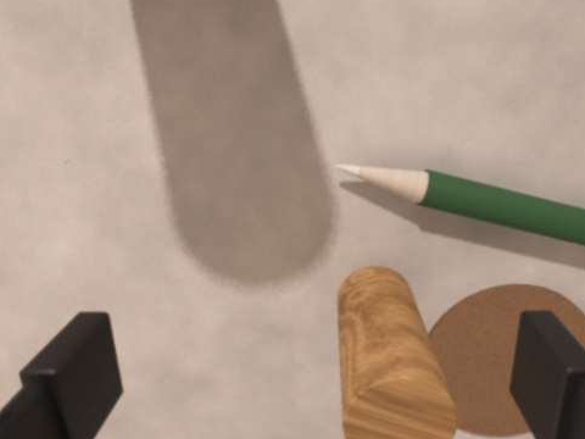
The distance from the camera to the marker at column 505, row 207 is 19.7 centimeters.
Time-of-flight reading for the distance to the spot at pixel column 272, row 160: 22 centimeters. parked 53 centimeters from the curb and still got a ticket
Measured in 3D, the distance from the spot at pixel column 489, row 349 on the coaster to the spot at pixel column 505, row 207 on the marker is 8.9 centimeters.
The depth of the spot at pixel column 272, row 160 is 22 centimeters.
